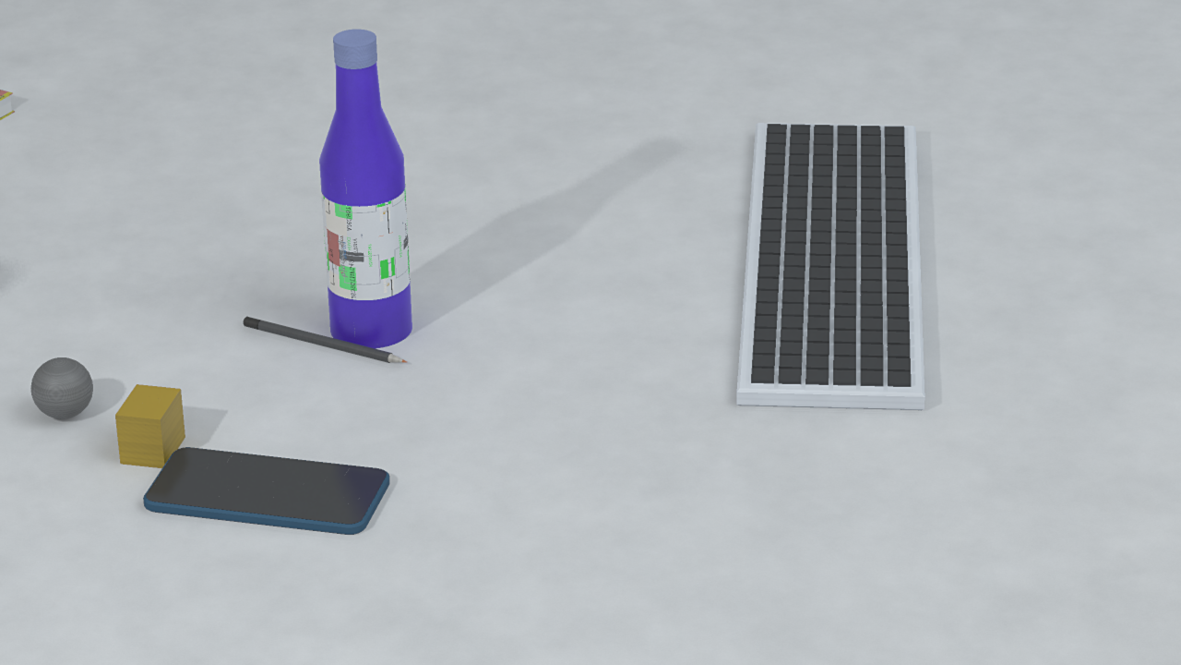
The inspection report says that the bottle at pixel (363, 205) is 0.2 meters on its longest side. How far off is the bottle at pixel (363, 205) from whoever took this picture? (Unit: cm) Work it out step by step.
True span = 20.0 cm, as given
Edges: (353, 29), (372, 347)
Span in the image = sqrt((372 - 353)^2 + (347 - 29)^2) = 319 px
Focal length: about 3090 px
Depth = focal length * true span / span in the image = 3090 * 20.0 / 319 = 193.7 cm
